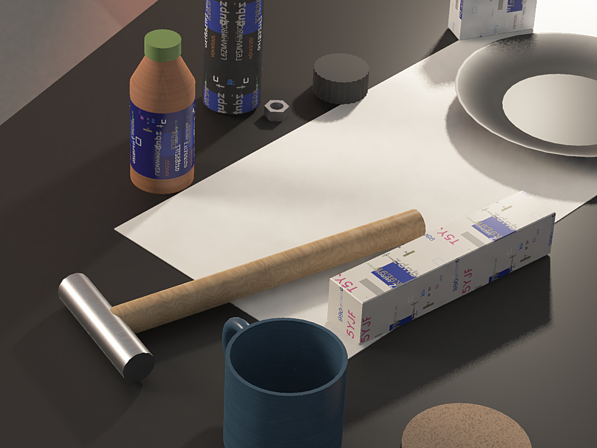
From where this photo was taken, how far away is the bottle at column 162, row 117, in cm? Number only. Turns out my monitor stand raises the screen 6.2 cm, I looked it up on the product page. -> 170
